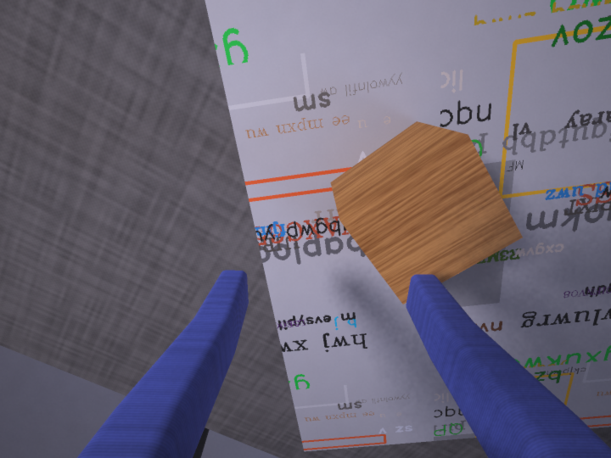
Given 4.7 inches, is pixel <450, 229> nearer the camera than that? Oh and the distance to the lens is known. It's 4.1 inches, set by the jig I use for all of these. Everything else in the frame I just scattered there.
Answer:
Yes
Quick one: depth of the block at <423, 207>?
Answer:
4 inches
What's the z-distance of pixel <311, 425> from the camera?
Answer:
8.3 inches
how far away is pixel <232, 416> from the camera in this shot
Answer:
8.2 inches
